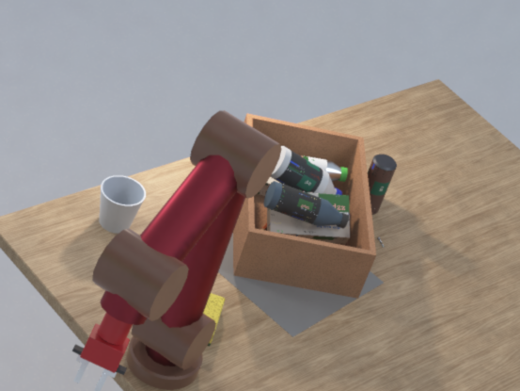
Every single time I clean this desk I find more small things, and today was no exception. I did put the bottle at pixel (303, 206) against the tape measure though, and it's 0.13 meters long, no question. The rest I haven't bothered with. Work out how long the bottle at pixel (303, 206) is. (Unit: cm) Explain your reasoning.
Actual size ≈ 13.0 cm (your figure)
So the length is 13.0 cm.
